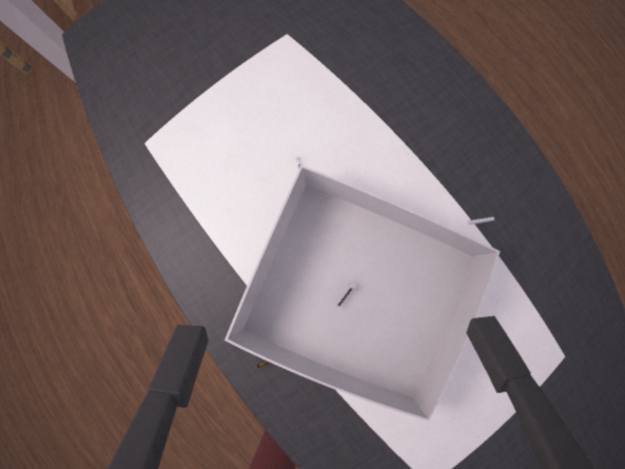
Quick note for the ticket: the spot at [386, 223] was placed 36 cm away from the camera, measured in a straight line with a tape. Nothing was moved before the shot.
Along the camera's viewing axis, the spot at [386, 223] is 36 cm out.
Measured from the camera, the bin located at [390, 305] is 34.9 cm away.
